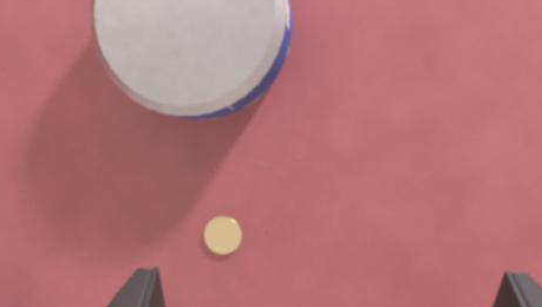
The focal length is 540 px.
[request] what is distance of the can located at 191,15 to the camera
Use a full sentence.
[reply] In camera coordinates, the can located at 191,15 has a depth of 22.3 cm.
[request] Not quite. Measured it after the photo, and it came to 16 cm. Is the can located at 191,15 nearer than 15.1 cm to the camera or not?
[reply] no
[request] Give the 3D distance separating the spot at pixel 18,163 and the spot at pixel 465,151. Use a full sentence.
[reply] The distance from the spot at pixel 18,163 to the spot at pixel 465,151 is 15.7 cm.
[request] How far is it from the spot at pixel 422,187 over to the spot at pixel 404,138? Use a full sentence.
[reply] The segment joining the spot at pixel 422,187 and the spot at pixel 404,138 has a length of 1.7 cm.
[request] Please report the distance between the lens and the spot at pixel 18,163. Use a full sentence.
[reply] The range from the camera to the spot at pixel 18,163 is 19.4 cm.
